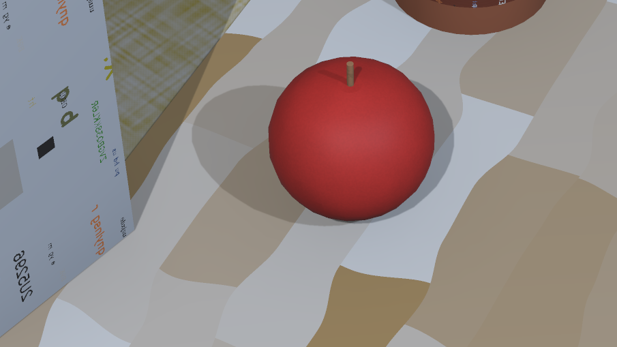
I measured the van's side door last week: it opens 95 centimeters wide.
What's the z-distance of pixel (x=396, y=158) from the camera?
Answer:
69.7 centimeters
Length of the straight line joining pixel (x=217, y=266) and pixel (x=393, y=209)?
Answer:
6.8 centimeters
